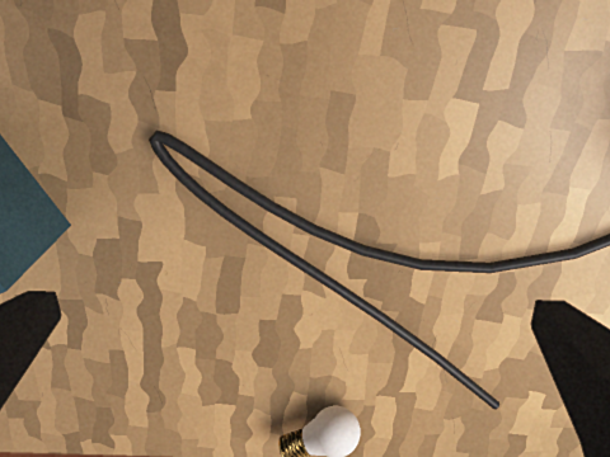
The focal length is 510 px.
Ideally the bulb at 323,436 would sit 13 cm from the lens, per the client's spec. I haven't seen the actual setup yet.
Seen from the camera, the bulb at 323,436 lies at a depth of 25 cm.
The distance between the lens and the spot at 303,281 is 23 cm.
